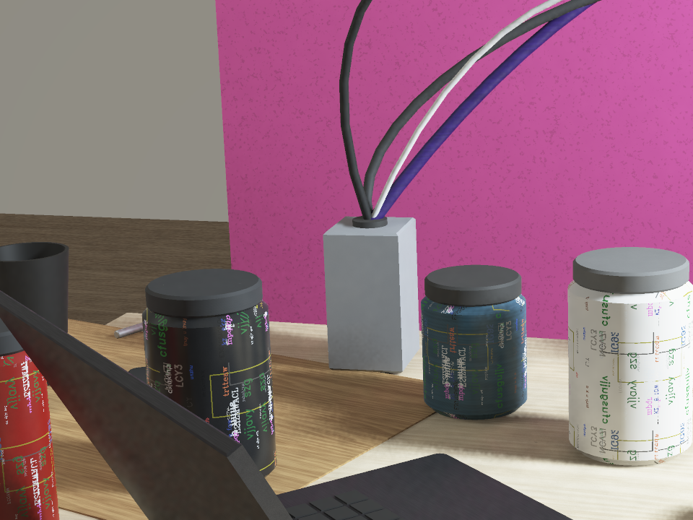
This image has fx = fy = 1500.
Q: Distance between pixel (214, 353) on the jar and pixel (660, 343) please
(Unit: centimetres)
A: 30.1
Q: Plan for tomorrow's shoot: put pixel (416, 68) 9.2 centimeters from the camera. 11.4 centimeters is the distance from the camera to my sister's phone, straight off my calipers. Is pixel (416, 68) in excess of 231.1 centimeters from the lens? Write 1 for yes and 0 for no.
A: 0
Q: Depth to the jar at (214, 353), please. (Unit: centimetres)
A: 99.1
